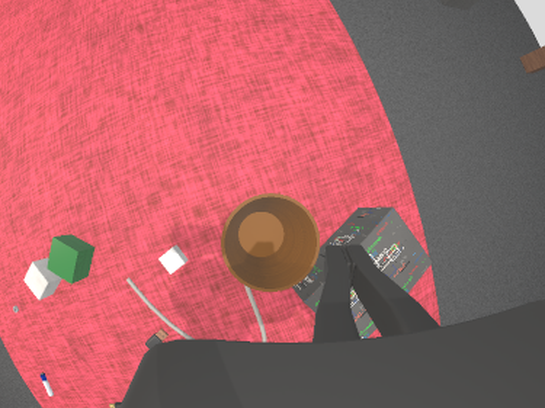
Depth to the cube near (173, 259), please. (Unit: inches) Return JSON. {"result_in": 10.7}
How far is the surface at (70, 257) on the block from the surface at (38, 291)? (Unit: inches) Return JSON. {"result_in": 3.4}
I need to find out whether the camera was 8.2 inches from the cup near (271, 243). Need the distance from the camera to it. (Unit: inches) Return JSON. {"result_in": 12.1}
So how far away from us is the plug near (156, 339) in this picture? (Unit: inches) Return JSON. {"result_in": 10.9}
